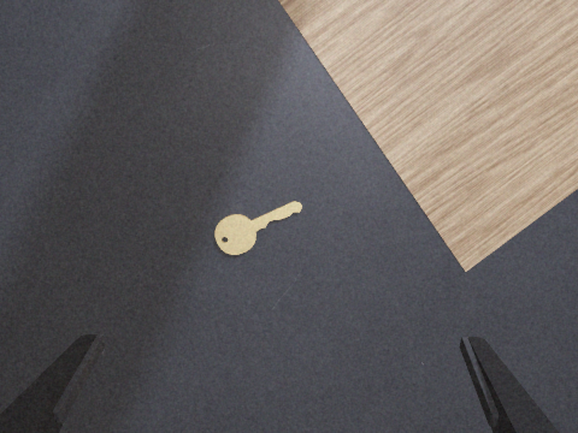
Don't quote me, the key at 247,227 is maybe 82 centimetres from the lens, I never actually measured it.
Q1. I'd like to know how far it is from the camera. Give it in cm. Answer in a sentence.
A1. It's roughly 31 centimetres from the lens.

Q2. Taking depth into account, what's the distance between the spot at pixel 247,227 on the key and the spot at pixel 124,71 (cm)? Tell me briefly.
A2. ~11.8 centimetres

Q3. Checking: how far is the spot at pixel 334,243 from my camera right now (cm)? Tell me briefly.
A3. Estimated at 32 centimetres.

